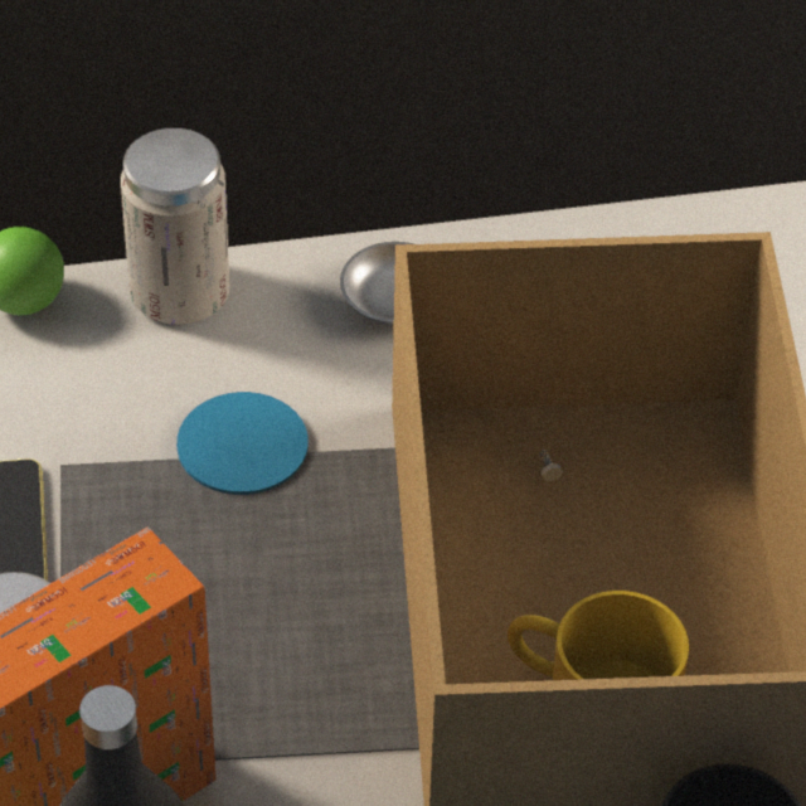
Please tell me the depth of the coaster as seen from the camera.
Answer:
198 cm
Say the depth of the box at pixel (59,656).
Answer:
161 cm
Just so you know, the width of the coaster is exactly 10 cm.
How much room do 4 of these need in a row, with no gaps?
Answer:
40 cm
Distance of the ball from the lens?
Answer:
213 cm
